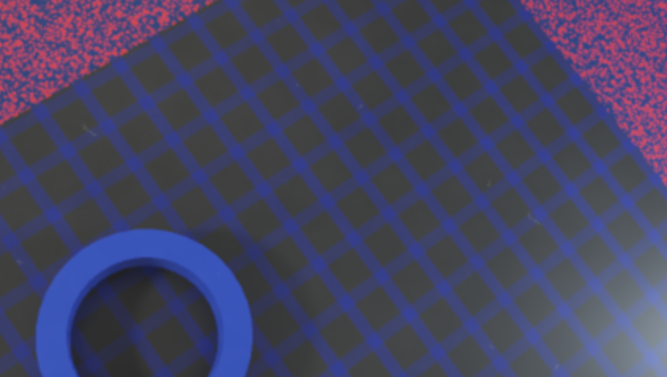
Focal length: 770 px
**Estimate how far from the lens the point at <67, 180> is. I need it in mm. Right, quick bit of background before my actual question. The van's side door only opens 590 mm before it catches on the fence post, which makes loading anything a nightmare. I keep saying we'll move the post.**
around 398 mm

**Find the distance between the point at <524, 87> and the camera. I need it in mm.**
around 485 mm

